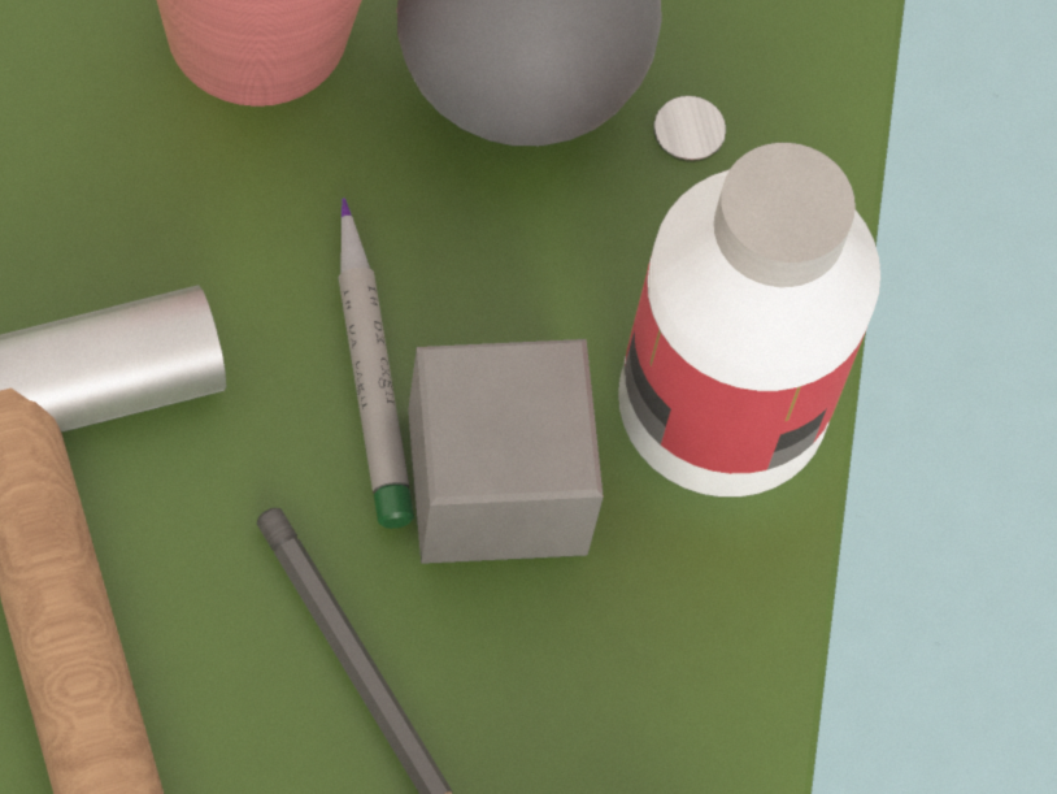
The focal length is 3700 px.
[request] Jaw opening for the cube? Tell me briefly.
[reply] About 4.4 cm.
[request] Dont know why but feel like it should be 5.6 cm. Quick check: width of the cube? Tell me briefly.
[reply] I'd put it at 4.4 cm.
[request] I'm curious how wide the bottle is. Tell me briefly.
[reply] I'd put it at 5.1 cm.
